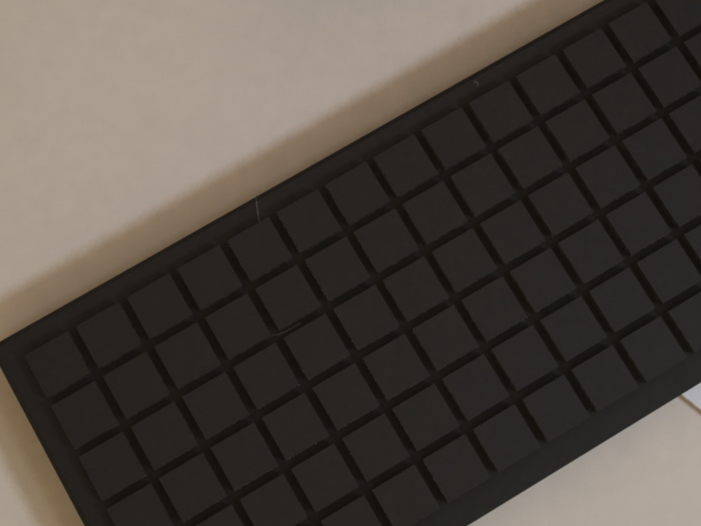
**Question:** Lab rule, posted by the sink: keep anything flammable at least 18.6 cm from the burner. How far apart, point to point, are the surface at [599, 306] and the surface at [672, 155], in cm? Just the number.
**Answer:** 5.9

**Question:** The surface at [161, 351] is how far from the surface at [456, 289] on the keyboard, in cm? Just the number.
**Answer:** 9.9

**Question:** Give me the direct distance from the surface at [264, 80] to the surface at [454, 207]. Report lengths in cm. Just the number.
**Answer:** 8.6

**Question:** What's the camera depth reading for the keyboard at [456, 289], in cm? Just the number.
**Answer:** 37.5

